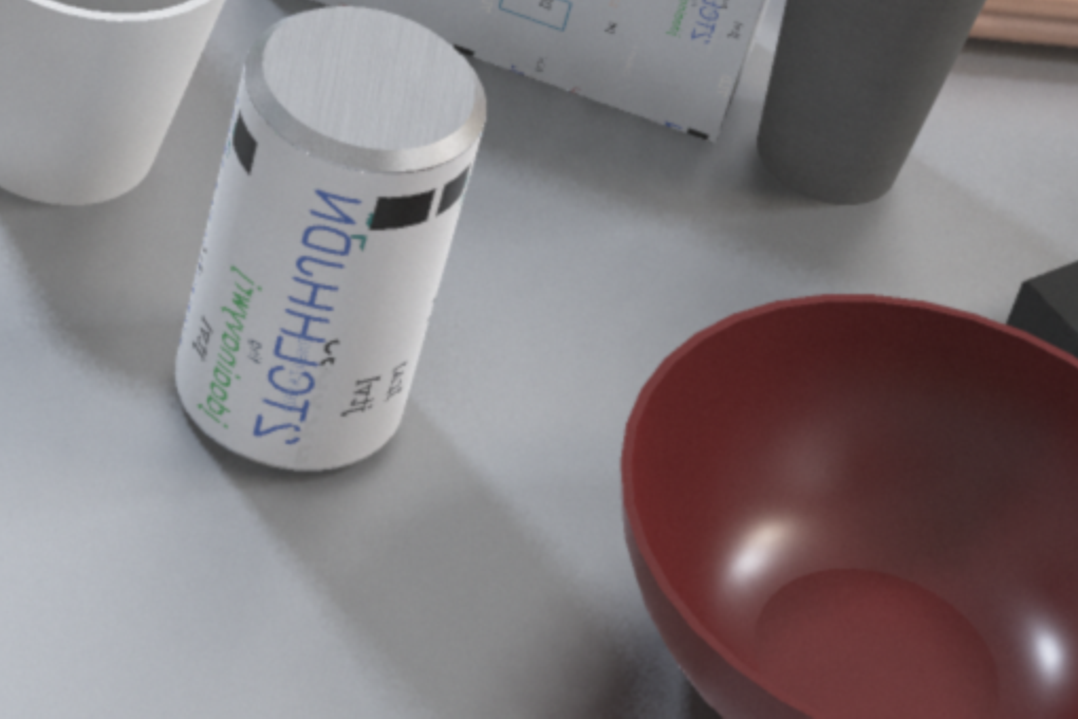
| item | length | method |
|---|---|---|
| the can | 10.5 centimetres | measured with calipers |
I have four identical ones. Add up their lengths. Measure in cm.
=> 42 centimeters
